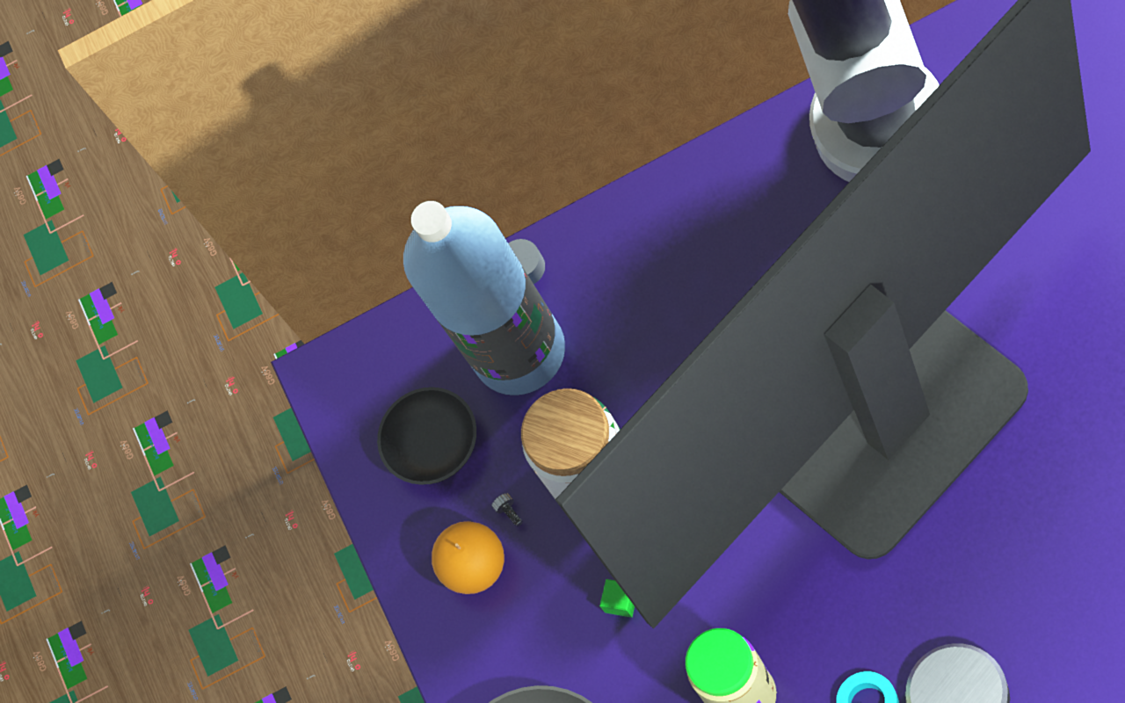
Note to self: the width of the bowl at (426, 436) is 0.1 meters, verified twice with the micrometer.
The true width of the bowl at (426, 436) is 0.1 meters.
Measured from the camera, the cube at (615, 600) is 2.8 meters away.
